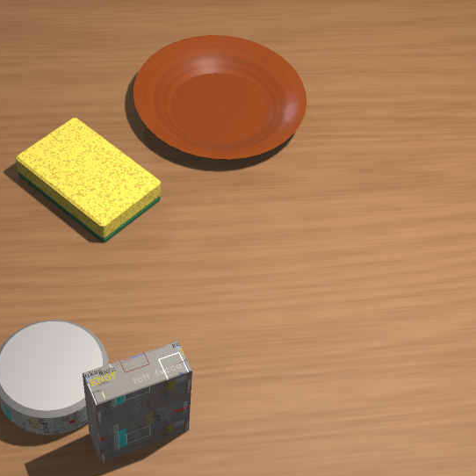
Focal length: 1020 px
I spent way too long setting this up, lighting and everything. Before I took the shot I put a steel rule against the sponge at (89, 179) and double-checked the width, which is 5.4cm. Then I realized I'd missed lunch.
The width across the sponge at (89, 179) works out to 5.4cm.
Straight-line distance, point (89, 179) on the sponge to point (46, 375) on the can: 14.5cm.
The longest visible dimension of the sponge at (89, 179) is 8.1cm.
